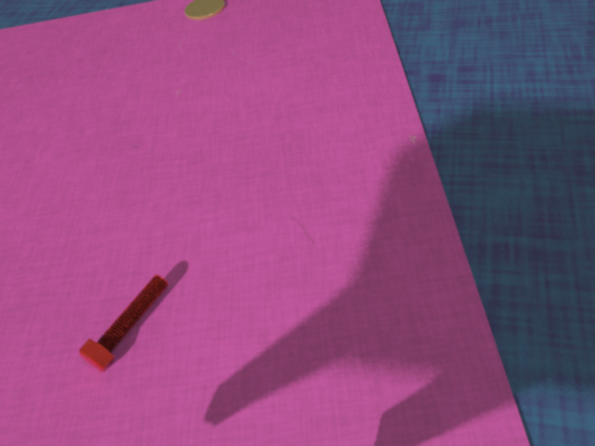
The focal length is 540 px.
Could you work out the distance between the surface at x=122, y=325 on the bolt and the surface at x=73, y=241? 55 millimeters
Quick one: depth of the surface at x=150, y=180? 224 millimeters
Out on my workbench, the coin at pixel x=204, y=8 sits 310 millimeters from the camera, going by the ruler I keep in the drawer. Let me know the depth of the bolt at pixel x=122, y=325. 169 millimeters
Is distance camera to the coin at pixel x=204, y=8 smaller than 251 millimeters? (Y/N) N
